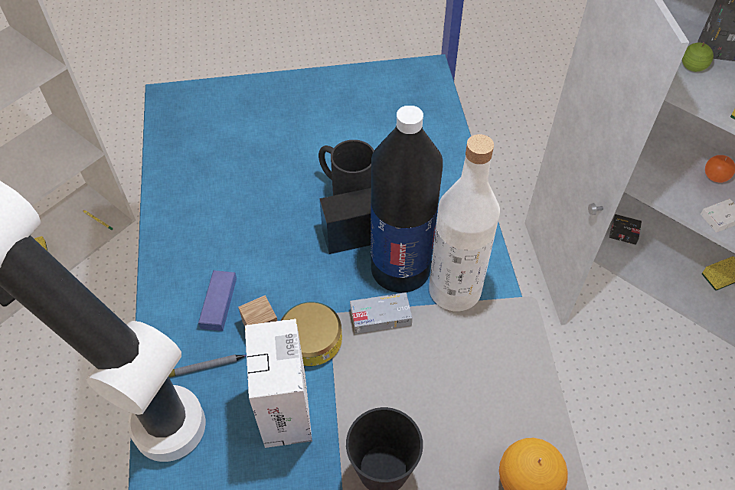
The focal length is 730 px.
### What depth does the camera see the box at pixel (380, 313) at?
39.9 in

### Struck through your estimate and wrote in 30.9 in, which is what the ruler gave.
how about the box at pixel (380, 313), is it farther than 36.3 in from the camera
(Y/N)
N

